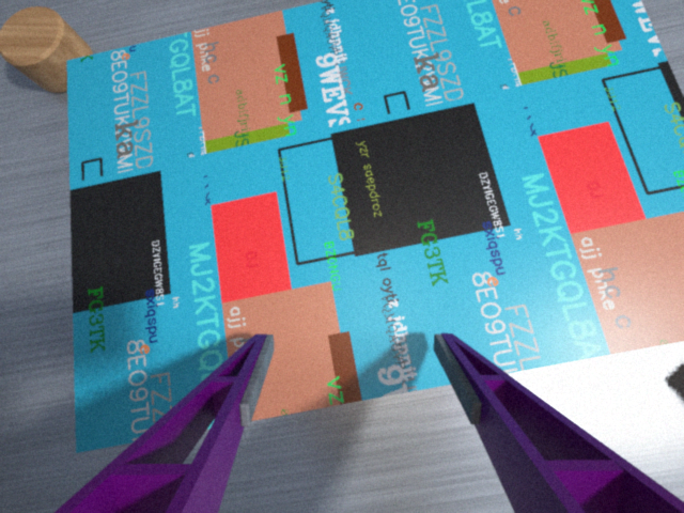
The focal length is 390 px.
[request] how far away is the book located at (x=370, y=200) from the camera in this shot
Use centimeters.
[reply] 15 centimeters
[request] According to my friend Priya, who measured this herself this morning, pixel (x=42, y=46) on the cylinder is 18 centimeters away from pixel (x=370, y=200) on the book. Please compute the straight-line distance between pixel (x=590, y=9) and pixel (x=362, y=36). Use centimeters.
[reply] 10 centimeters
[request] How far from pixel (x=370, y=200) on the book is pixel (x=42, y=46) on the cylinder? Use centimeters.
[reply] 18 centimeters
